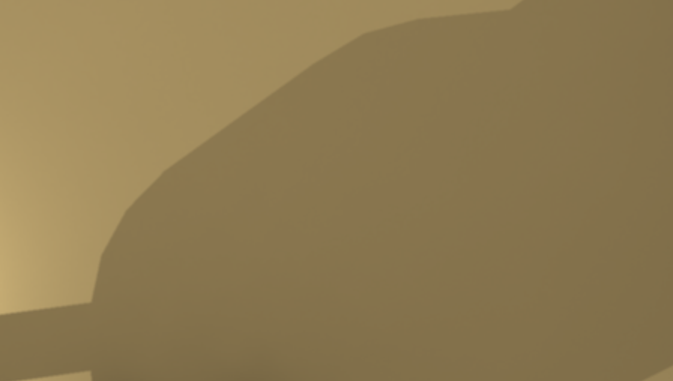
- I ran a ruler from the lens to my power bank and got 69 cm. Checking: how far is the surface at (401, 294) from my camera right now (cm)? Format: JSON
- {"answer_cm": 11.6}
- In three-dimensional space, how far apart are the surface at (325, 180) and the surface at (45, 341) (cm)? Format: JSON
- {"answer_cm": 4.9}
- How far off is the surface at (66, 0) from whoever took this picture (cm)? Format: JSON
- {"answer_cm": 9}
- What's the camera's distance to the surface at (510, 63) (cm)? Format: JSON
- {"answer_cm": 10.9}
